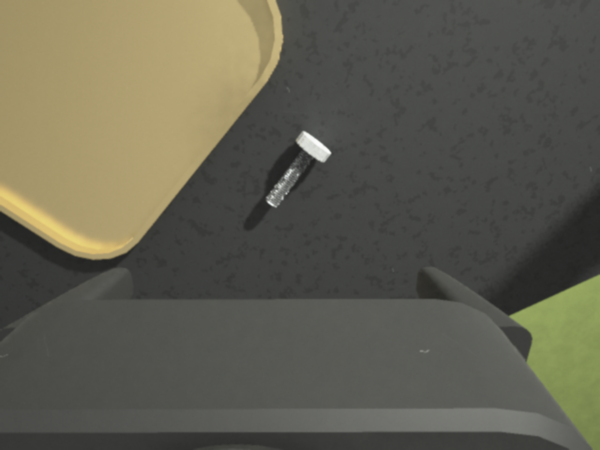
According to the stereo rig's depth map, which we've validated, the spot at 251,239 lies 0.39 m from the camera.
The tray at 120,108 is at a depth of 0.33 m.
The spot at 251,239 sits 0.39 m from the camera.
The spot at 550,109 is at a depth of 0.35 m.
